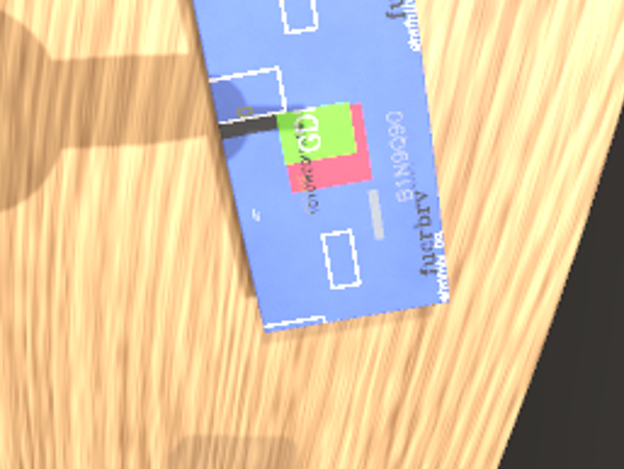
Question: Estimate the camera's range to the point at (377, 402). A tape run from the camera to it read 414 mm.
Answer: 414 mm

